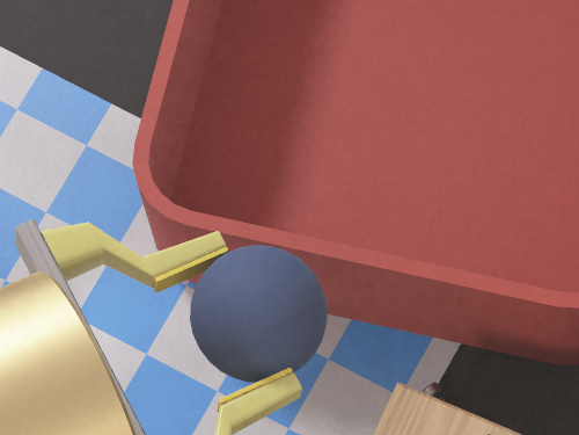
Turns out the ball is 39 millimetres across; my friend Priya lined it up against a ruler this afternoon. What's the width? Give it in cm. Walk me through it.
Actual size ~ 3.9 cm, as given
No estimate is needed, so the answer is 3.9 cm.
